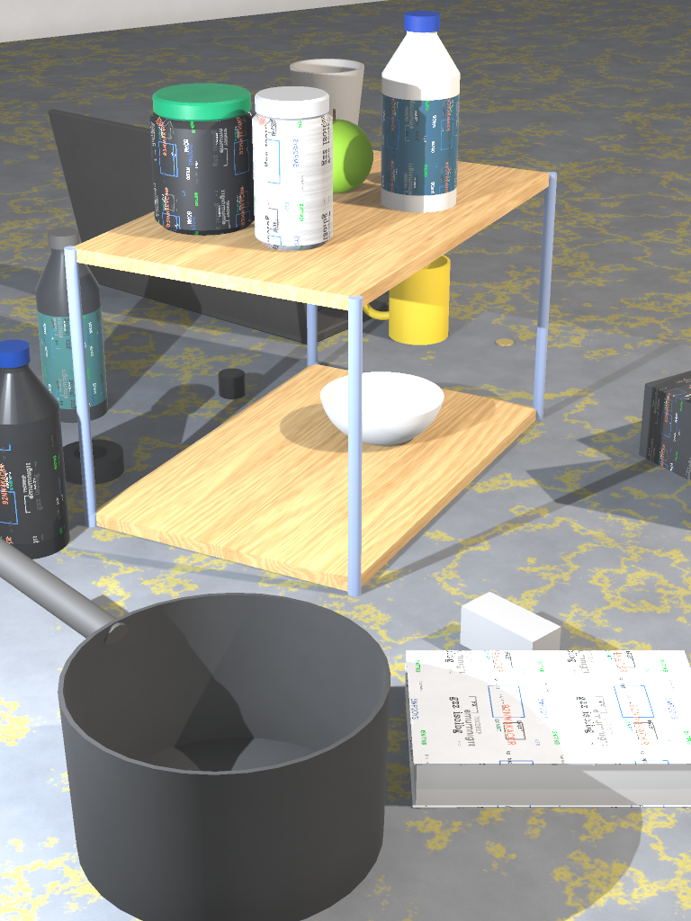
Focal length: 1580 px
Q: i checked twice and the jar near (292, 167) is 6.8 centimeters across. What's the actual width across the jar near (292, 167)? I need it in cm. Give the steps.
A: True size = 6.8 cm (as stated)
There's nothing to calculate: the width is 6.8 cm.
